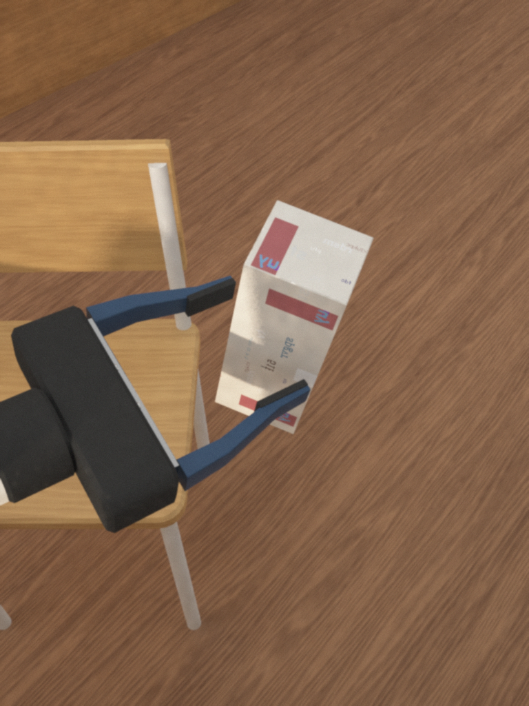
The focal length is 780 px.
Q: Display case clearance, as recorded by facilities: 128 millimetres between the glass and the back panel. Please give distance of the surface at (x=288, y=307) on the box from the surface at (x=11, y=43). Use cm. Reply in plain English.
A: Close to 242.7 cm.
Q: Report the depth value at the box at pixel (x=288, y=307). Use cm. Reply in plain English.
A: Depth: 53.4 cm.
